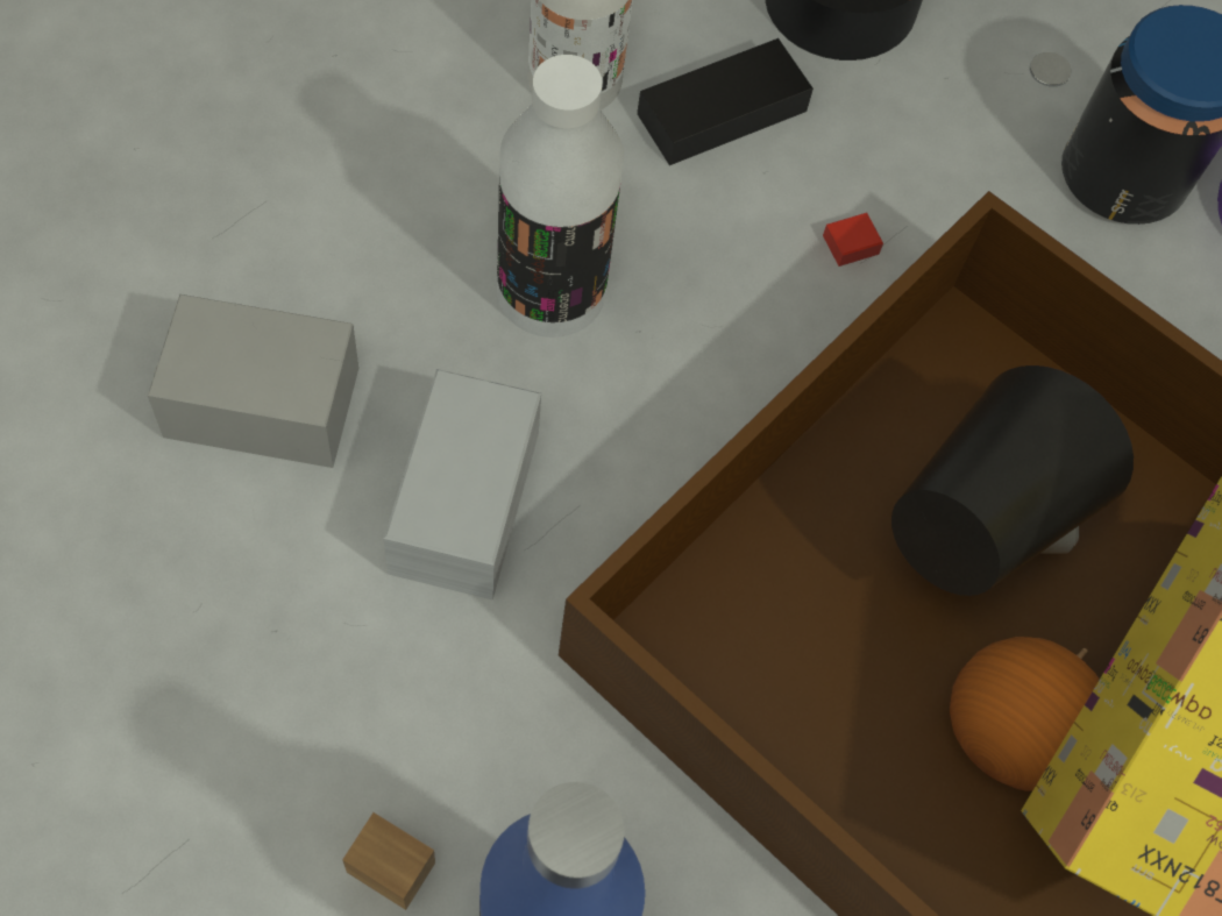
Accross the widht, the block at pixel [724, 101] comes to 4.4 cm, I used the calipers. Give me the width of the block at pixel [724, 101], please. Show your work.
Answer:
Physical size = 4.4 cm, as given
No estimate is needed, so the answer is 4.4 cm.
